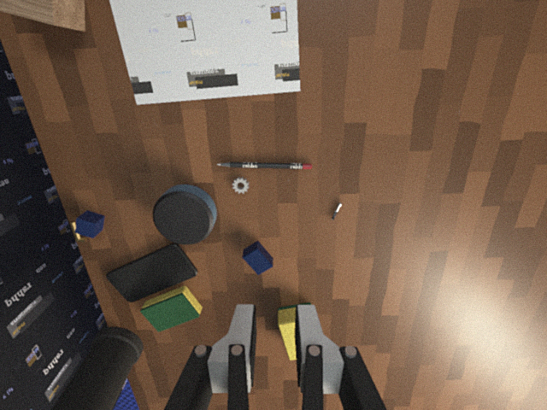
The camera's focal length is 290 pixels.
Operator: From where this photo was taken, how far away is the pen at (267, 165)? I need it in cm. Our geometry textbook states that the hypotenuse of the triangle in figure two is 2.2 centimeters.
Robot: 39.8 centimeters
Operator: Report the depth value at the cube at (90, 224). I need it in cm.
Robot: 41.9 centimeters
